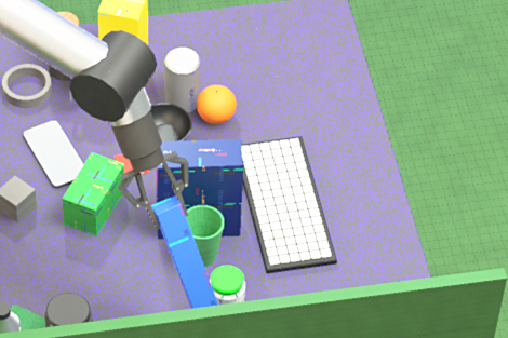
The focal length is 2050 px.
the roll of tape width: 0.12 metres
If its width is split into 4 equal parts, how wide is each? 0.03 metres
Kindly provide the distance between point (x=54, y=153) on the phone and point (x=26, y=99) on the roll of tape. 0.18 metres
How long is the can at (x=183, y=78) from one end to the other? 0.15 metres
